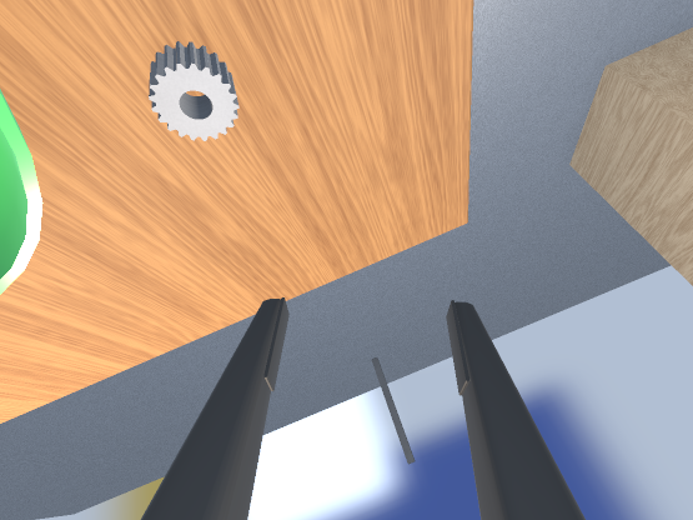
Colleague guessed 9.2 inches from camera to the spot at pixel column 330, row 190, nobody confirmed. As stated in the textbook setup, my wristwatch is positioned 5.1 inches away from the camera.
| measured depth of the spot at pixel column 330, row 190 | 7.9 inches |
